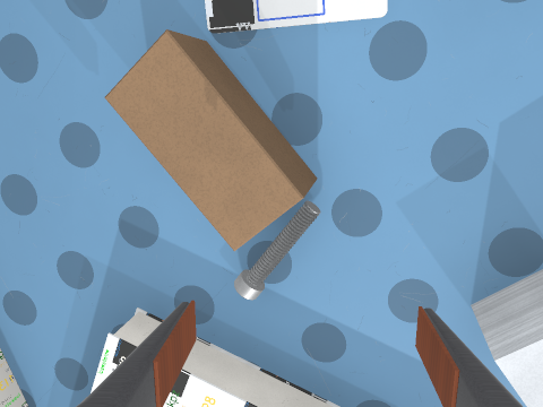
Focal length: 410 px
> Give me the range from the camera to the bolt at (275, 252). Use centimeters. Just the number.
21.3
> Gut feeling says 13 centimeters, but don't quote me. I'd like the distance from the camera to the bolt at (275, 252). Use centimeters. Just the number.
21.3
